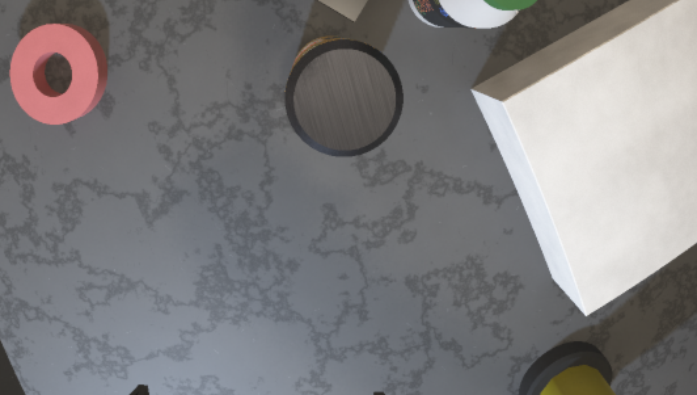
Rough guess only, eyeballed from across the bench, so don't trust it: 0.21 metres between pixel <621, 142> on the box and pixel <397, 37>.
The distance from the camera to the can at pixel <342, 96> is 0.231 metres.
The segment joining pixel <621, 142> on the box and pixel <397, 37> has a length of 0.167 metres.
